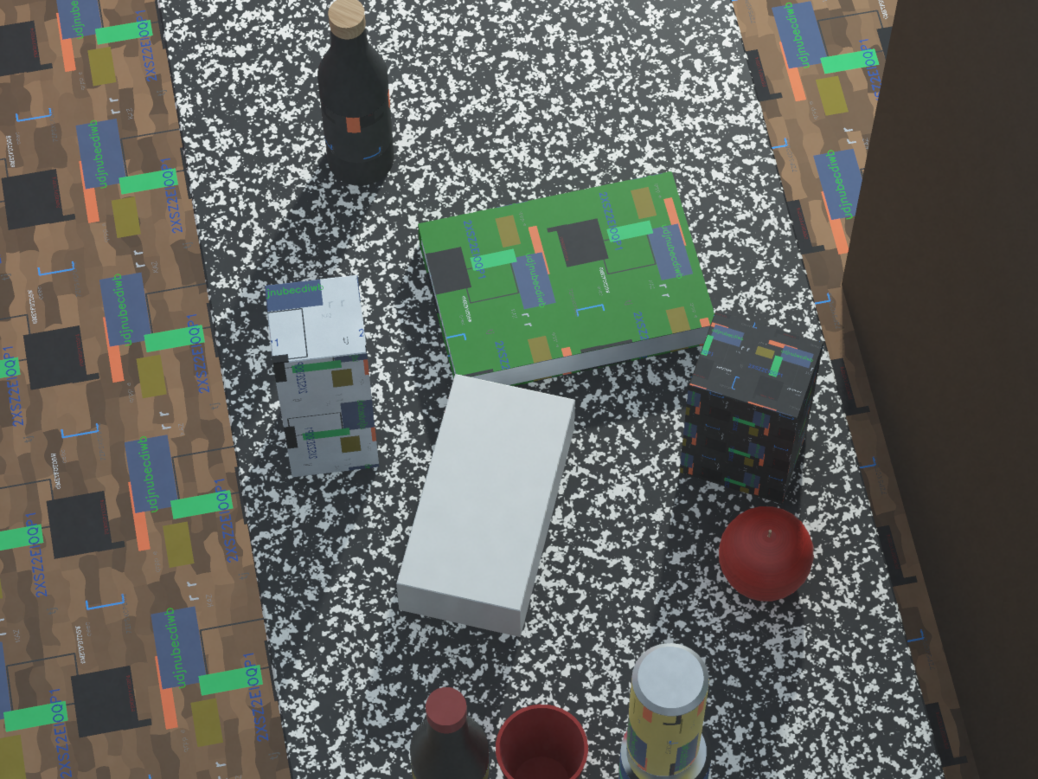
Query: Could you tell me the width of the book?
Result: About 0.16 m.
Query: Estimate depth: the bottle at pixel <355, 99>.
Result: About 2.52 m.
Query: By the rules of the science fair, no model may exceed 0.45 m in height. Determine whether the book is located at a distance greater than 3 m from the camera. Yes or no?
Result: No.
